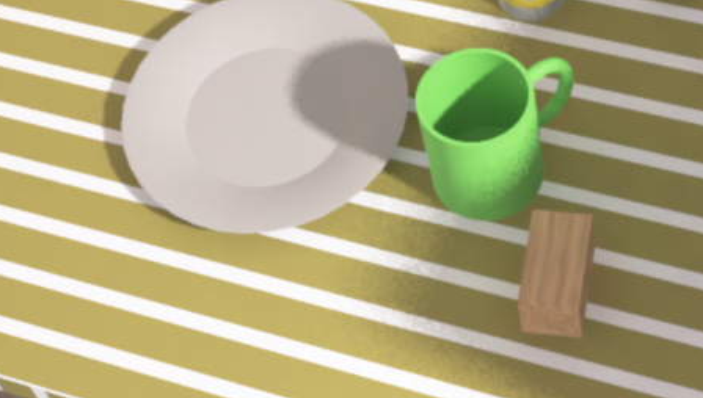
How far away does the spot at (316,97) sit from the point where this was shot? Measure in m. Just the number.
1.42
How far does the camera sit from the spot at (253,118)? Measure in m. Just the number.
1.42
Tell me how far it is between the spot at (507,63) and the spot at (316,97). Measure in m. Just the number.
0.17
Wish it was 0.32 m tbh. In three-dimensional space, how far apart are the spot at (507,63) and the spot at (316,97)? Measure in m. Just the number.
0.17
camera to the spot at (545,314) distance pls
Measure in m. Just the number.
1.28
